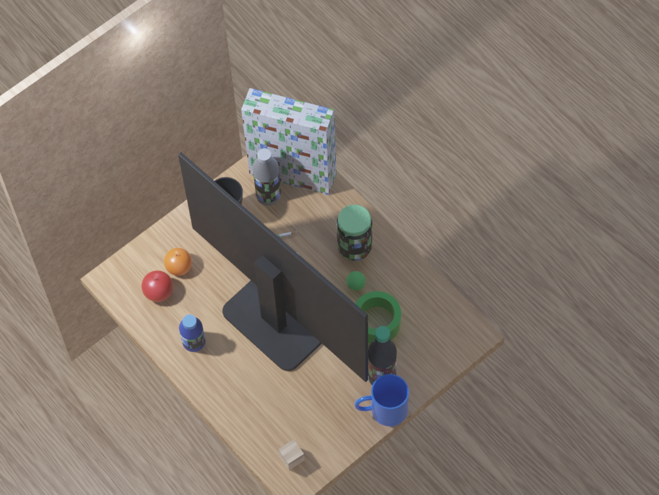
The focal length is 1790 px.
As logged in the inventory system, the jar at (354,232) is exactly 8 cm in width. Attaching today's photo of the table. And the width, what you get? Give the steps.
Physical span = 8.0 cm (given)
So the width is 8.0 cm.
